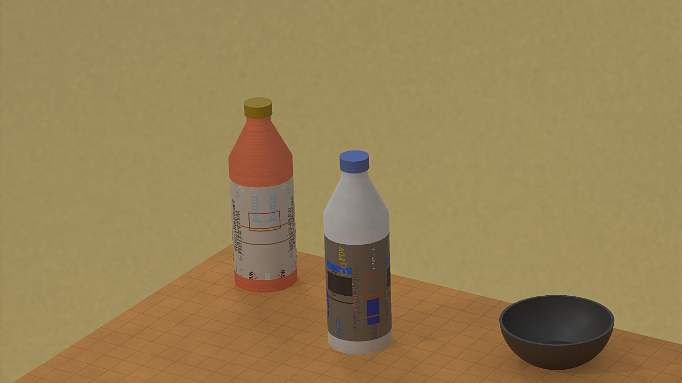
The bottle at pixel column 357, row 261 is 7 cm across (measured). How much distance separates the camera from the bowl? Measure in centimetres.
294 cm
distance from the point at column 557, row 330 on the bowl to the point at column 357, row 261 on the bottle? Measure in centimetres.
24 cm
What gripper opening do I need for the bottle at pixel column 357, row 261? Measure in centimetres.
7 cm
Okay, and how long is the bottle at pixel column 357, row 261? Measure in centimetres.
23 cm
